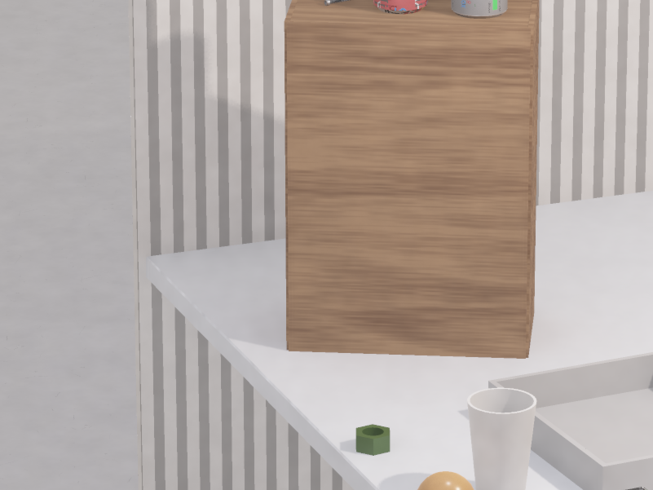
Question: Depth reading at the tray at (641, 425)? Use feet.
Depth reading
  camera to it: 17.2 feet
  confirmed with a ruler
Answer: The scene depth at the tray at (641, 425) is 17.2 feet.

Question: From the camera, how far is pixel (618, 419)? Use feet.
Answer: In camera coordinates, pixel (618, 419) has a depth of 17.3 feet.

